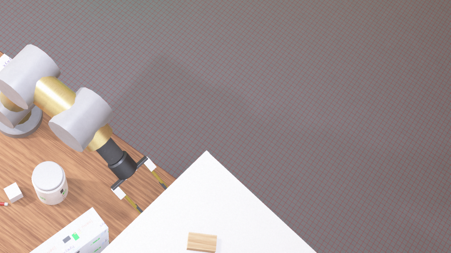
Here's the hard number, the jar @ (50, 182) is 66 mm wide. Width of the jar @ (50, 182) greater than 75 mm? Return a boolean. false
